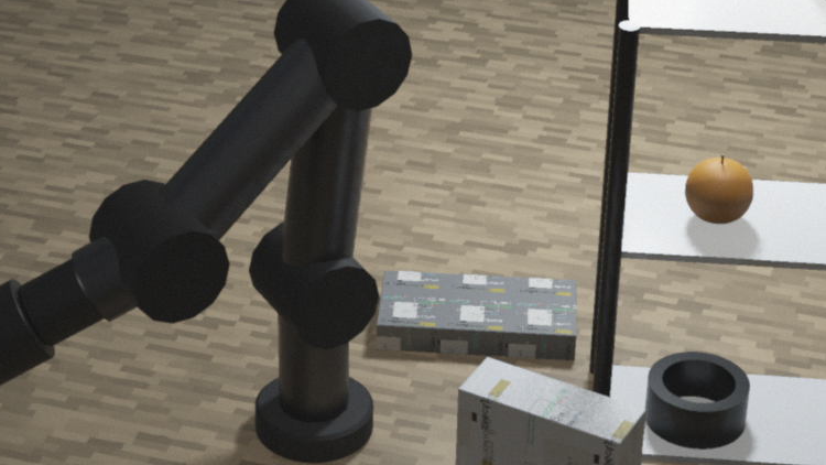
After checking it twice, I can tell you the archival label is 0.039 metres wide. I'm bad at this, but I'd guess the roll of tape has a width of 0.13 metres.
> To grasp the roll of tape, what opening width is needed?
roughly 0.1 metres
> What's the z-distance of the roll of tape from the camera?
About 2.15 metres from the camera.
